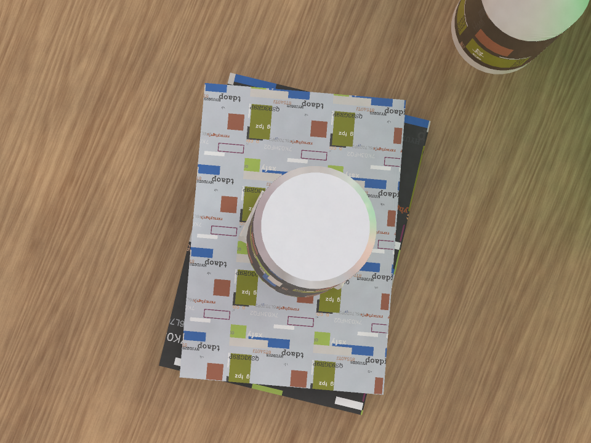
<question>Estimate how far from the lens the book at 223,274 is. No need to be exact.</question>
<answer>107cm</answer>
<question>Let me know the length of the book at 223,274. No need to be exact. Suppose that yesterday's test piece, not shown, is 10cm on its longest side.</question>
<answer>18cm</answer>
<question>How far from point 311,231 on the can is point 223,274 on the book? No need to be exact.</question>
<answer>16cm</answer>
